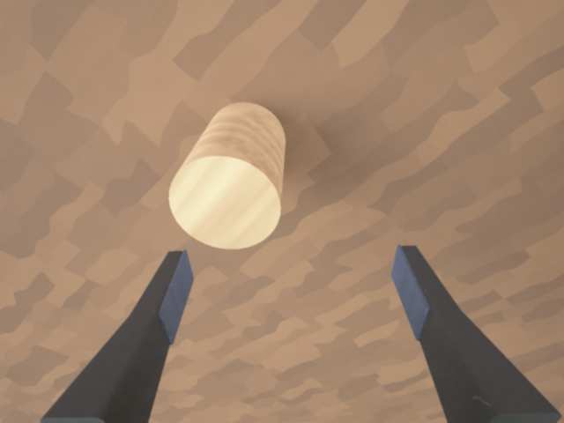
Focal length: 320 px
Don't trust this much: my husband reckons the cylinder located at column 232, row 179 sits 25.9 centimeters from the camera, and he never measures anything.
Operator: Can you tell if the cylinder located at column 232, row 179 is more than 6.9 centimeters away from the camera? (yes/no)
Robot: Yes
